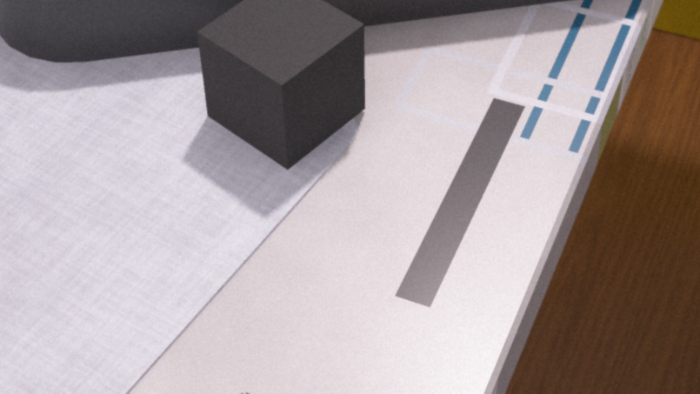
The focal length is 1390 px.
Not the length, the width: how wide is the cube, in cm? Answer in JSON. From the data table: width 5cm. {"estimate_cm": 5}
